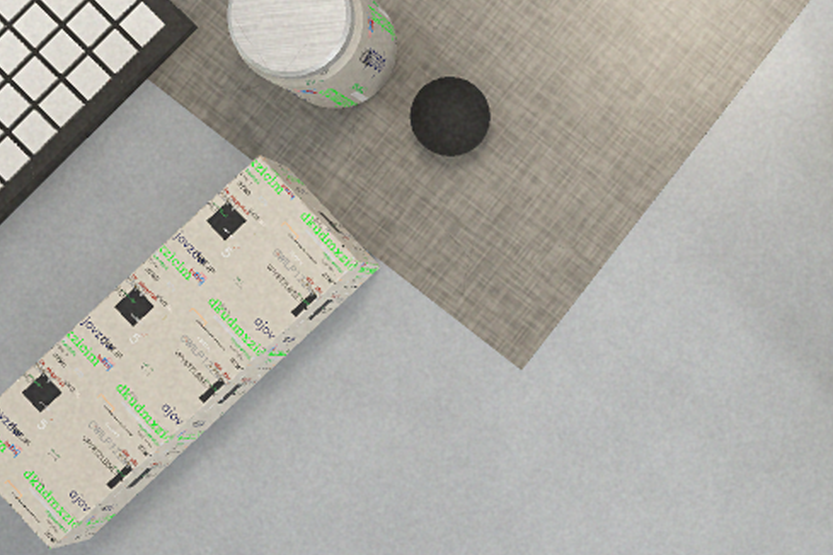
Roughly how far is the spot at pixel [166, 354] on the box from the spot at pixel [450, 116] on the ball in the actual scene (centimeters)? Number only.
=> 17.8
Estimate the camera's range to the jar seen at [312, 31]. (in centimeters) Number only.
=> 115.3
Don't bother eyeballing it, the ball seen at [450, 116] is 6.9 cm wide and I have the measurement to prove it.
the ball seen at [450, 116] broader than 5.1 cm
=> yes
